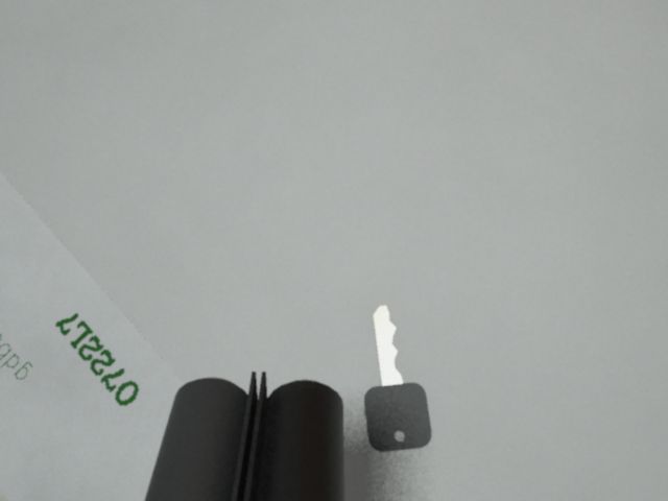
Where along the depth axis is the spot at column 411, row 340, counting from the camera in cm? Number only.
21.2
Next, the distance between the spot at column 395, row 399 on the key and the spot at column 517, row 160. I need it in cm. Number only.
10.9
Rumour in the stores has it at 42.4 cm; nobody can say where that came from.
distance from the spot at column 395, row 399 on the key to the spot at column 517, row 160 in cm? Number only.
10.9
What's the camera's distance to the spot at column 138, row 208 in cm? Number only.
24.2
